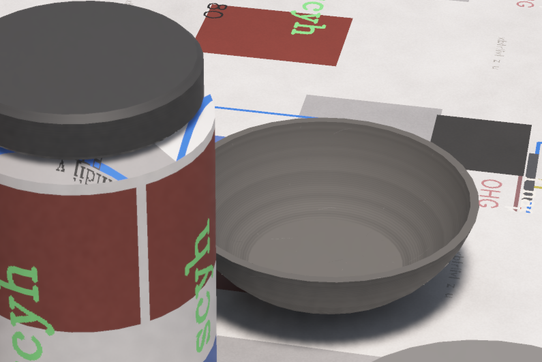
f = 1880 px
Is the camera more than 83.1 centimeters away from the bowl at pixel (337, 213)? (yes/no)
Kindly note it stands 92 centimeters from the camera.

yes

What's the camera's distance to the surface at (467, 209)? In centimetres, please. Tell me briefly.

86.4 centimeters from the camera.

